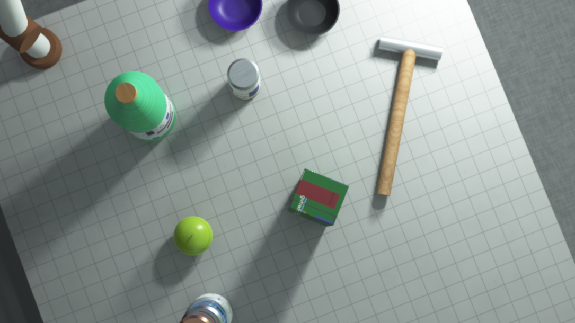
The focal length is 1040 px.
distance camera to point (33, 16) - 8.9 feet
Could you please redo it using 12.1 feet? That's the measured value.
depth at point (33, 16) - 12.1 feet
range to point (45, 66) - 8 feet
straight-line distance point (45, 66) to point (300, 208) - 2.4 feet
